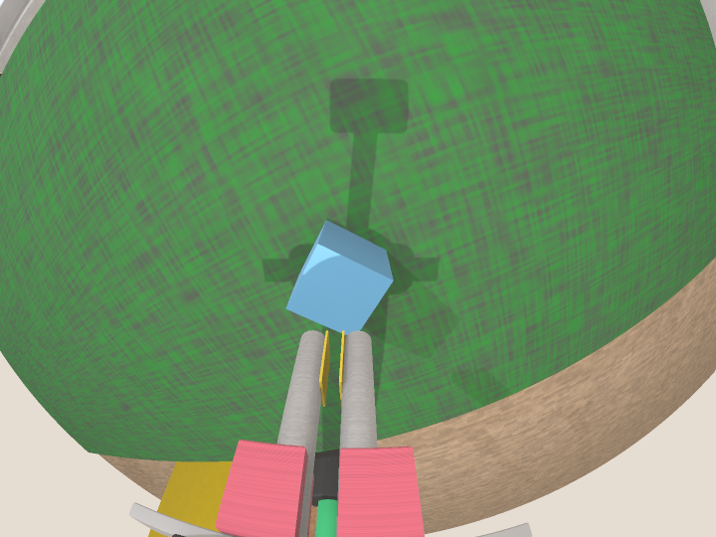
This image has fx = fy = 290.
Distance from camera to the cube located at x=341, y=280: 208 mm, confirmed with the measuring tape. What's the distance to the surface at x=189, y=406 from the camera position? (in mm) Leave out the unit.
371

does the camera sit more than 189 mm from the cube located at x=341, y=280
Yes.

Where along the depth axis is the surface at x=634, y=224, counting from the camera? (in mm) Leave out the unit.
245

